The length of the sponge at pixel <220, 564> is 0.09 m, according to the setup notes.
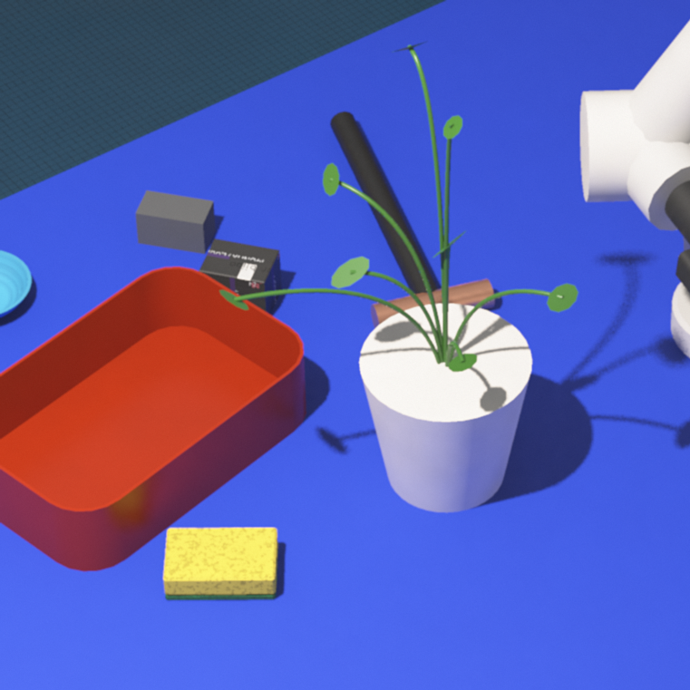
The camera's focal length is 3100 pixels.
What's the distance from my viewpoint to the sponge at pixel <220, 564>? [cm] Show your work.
Real size ~ 9.0 cm (given)
Opposite edges: (164, 563), (276, 563)
Size in the image = 276 - 164 = 112 px
Distance = focal length * real size / size in the image = 3100 * 9.0 / 112 = 249.1 cm
